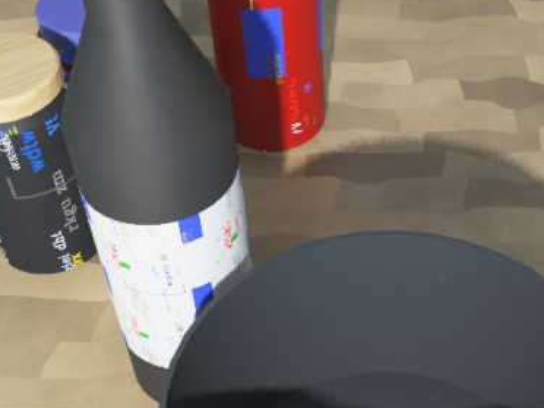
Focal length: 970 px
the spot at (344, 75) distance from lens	75.1cm
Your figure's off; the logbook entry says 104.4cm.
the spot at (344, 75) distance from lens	104.4cm
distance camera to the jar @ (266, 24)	85cm
